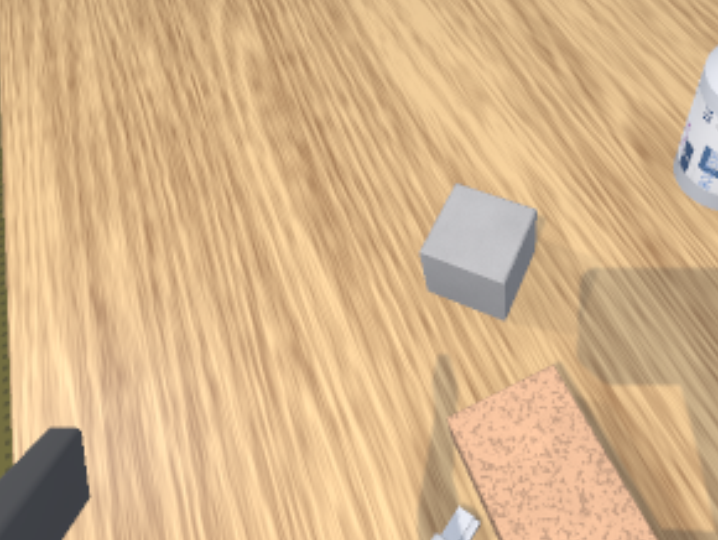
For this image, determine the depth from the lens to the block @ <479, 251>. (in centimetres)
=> 34.8 cm
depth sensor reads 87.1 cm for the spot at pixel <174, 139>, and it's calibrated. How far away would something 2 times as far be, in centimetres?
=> 174.2 cm
